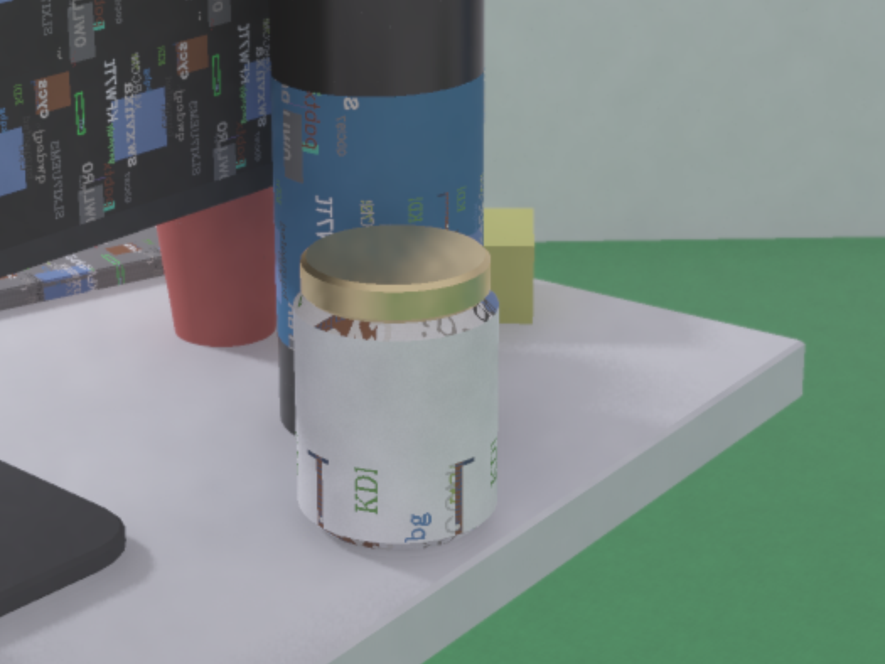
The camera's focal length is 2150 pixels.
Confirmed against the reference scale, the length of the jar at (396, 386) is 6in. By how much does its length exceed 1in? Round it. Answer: That comes to 5in.
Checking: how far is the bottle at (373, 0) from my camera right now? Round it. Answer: 40in from the camera.
